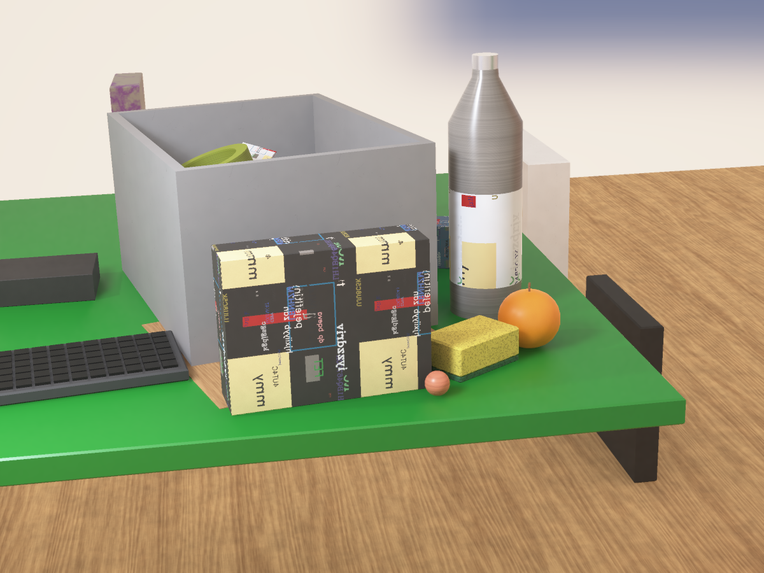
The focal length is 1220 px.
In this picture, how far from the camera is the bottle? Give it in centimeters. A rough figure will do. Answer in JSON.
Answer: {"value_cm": 142}
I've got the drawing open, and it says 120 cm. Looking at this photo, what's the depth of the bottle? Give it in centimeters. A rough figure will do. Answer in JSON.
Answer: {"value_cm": 120}
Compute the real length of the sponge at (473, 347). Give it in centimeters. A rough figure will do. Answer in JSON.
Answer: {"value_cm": 9}
